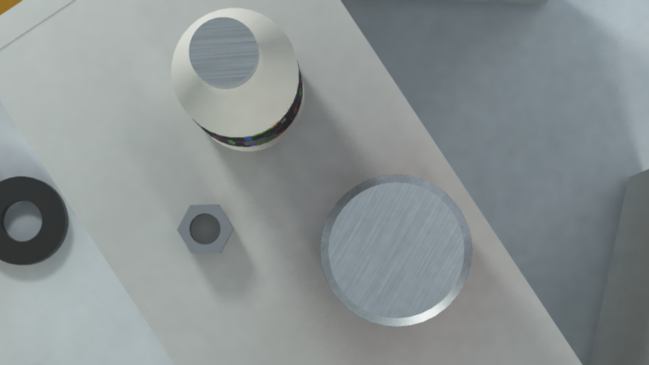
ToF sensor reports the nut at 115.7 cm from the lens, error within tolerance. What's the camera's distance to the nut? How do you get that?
Depth = 115.7 cm (as stated)
Answer: 115.7 cm
